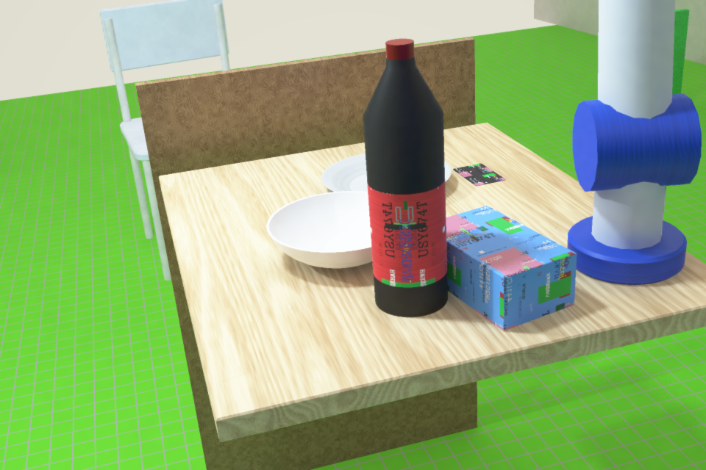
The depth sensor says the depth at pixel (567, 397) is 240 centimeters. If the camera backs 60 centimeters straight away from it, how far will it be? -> 300 centimeters
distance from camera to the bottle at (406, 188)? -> 102.9 centimeters
